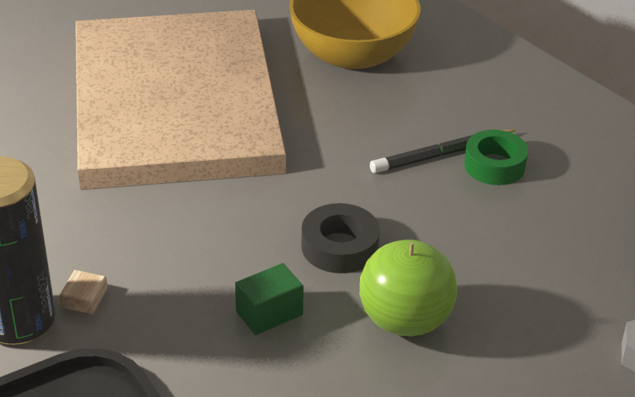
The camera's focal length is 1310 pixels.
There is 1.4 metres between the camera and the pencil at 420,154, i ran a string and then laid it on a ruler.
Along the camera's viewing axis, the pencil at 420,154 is 1.4 metres out.
